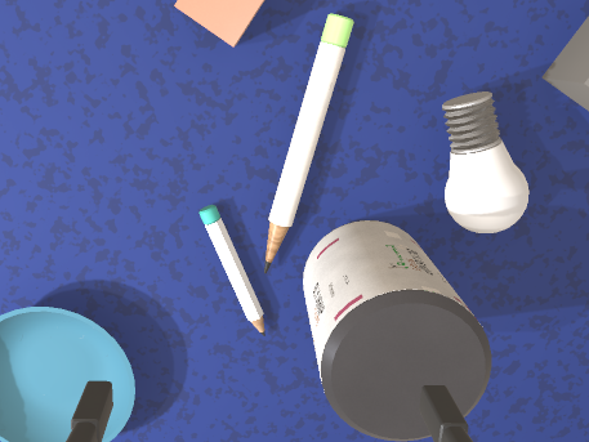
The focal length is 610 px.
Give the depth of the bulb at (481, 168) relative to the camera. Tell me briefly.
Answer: The depth is 12.6 inches.
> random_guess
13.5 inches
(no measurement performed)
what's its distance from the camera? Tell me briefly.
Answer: Approximately 12.6 inches.
